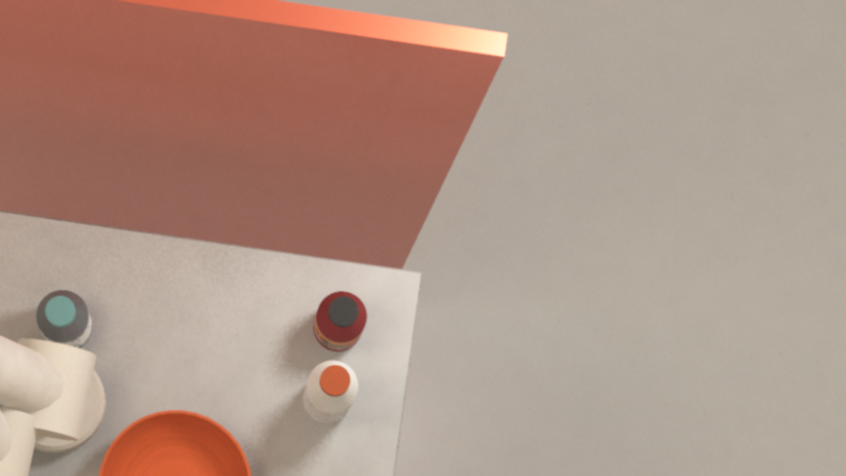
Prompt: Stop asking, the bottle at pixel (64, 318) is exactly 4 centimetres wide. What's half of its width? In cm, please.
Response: 2

